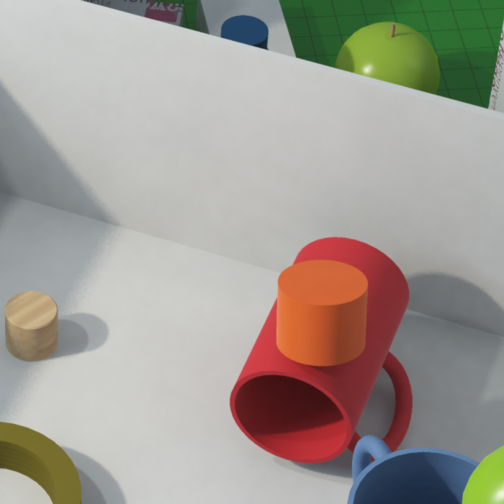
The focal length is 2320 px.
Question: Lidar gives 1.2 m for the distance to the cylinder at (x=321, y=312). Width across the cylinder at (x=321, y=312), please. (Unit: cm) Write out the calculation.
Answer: Depth: about 120.0 cm, as given
Opposite edges: (277, 311), (366, 313)
Size in pixels = sqrt((366 - 277)^2 + (313 - 311)^2) = 89 px
True size = depth * size in pixels / focal length = 120.0 * 89 / 2320 = 4.6 cm
